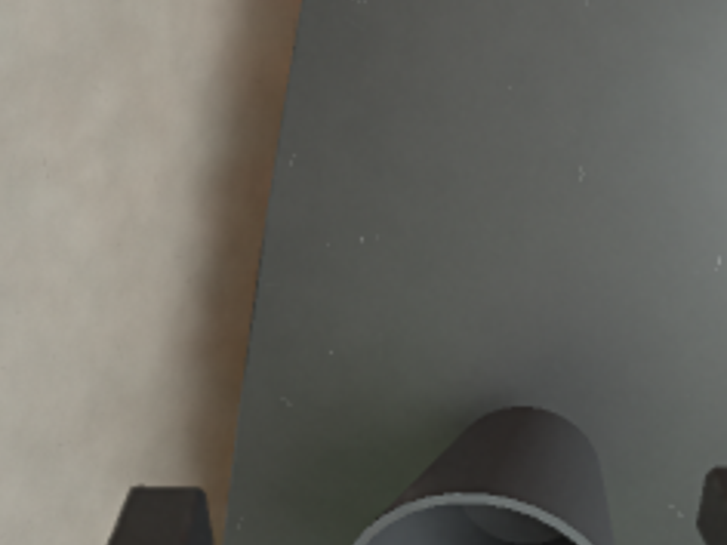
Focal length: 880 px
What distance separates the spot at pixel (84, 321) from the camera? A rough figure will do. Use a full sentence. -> The range from the camera to the spot at pixel (84, 321) is 37 cm.
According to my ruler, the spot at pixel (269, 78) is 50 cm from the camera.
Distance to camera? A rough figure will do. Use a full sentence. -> The distance from the camera to the spot at pixel (269, 78) is 50 cm.
